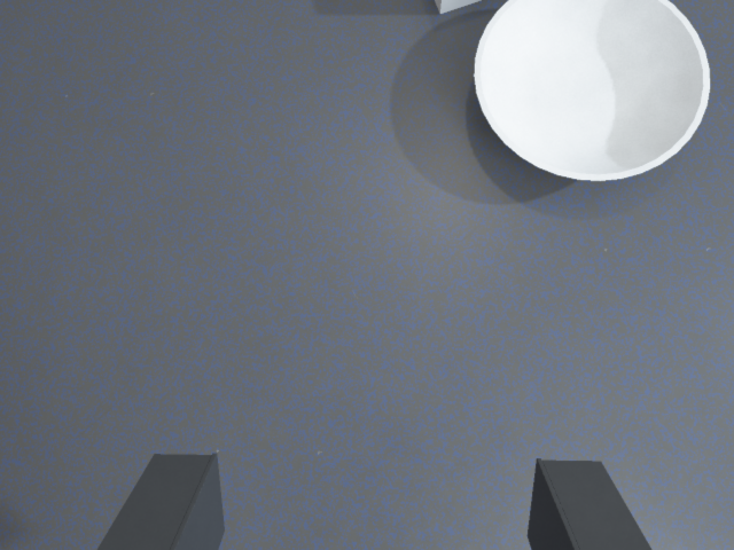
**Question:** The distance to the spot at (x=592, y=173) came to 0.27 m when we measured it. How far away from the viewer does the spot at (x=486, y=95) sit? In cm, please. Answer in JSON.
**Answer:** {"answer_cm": 28.2}

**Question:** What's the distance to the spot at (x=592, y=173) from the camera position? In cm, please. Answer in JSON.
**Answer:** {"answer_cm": 27}

